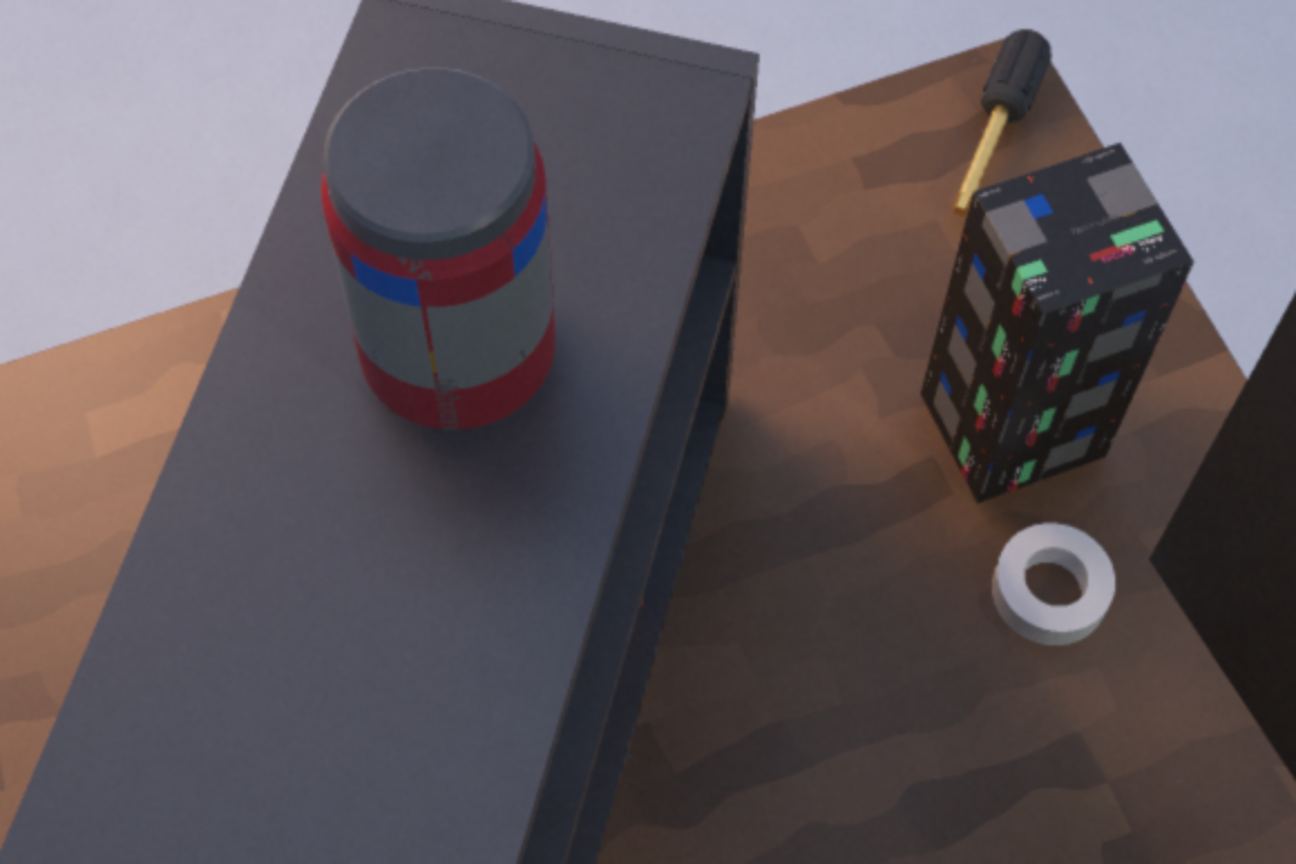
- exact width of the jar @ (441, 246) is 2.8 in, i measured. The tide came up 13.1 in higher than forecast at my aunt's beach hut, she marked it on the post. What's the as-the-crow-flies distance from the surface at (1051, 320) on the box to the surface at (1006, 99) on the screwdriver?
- 11.5 in
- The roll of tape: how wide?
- 2.2 in
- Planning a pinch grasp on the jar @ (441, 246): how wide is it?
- 2.8 in
